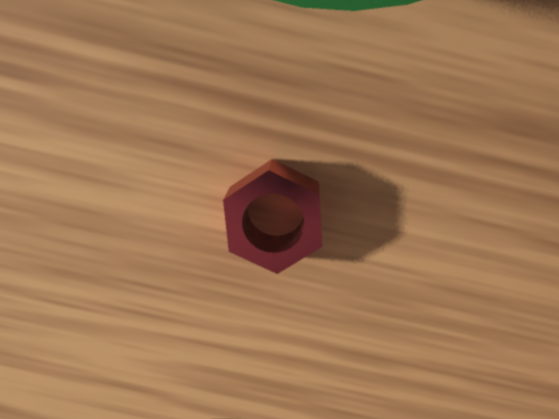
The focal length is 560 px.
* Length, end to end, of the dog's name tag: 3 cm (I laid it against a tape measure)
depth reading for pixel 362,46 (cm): 19
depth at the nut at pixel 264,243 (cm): 20
